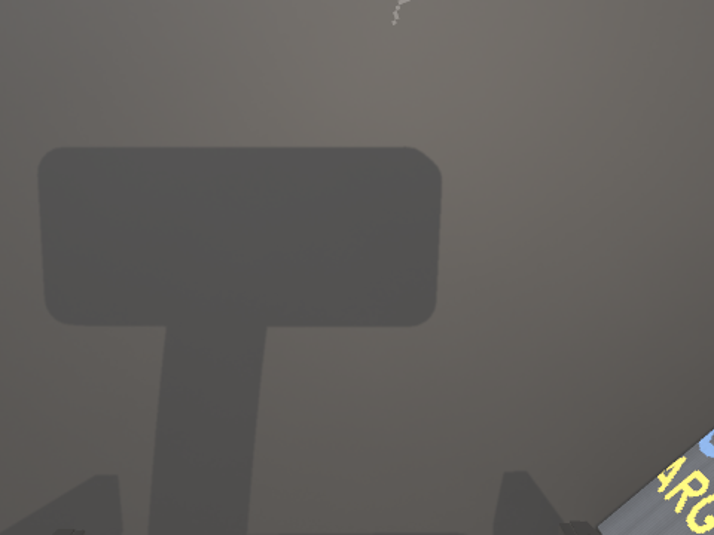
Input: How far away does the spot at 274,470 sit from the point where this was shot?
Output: approximately 0.131 m
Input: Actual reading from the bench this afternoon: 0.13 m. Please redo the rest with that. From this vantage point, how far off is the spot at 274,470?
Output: 0.13 m
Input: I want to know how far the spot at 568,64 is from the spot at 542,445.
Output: approximately 0.071 m
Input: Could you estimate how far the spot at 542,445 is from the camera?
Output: approximately 0.13 m
